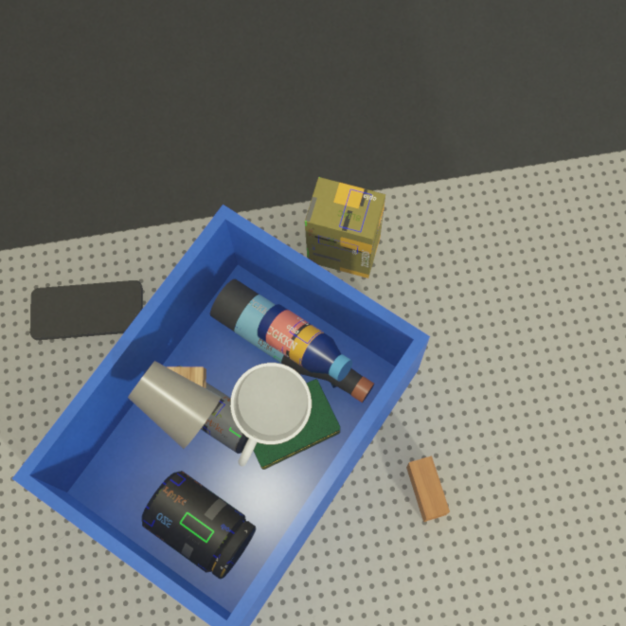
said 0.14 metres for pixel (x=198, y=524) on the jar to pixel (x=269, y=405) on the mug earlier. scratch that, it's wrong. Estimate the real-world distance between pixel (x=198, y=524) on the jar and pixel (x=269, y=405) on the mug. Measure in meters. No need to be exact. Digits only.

0.16

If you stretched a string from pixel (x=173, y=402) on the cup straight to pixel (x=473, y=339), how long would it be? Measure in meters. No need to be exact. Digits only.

0.43

